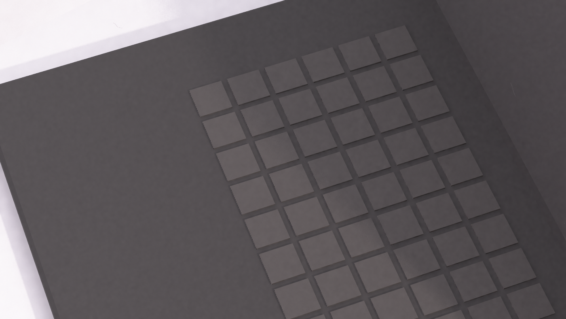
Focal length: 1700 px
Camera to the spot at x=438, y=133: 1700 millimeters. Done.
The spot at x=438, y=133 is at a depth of 1700 millimeters.
